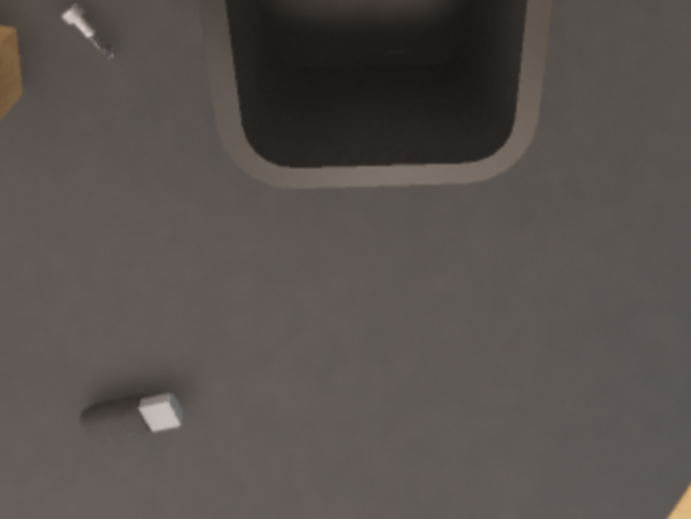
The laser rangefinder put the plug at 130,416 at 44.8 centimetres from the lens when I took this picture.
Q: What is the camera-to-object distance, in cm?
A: The camera is 44.8 centimetres from the plug at 130,416.
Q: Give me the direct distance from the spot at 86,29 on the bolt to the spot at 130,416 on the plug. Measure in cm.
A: Straight line: 22.7 centimetres.
